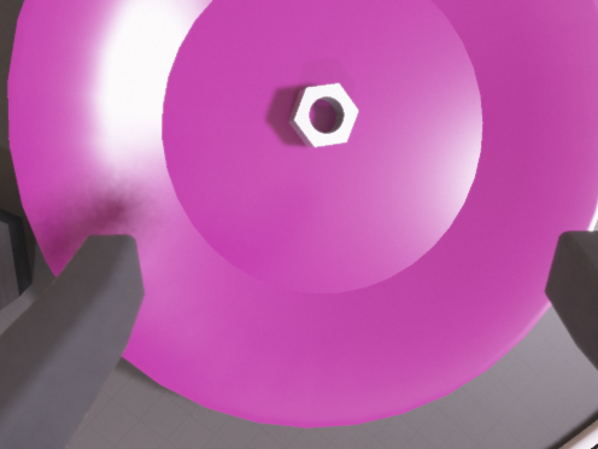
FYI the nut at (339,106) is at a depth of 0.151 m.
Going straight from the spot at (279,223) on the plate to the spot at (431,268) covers 0.044 m.
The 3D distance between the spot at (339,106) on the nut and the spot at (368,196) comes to 0.025 m.
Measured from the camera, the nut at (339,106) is 0.151 m away.
